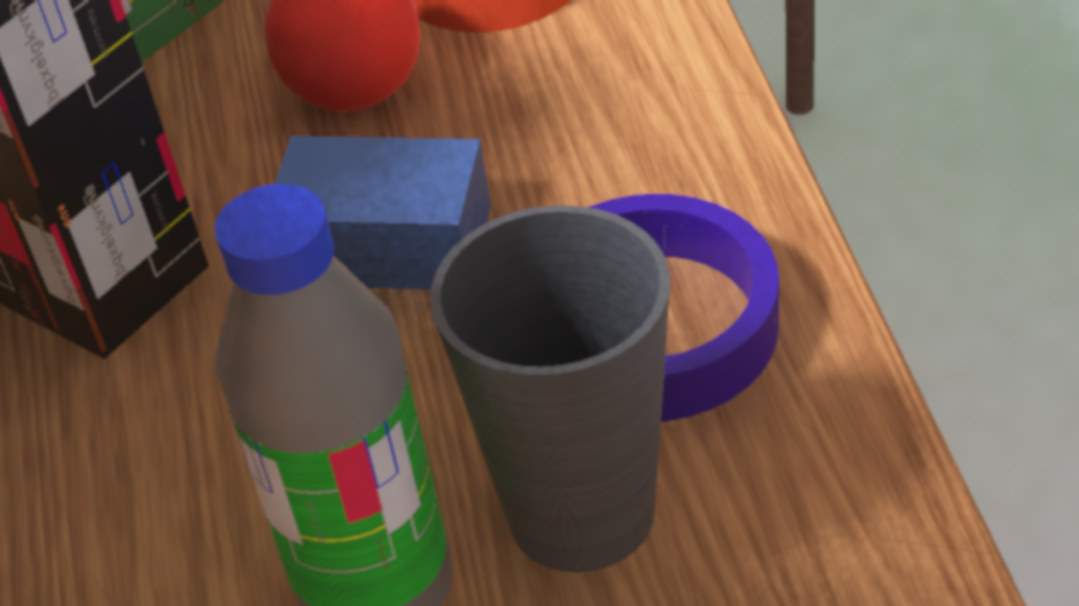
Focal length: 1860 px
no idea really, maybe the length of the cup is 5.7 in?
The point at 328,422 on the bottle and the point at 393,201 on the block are 7.5 in apart.
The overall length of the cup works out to 4.6 in.
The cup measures 2.5 in across.
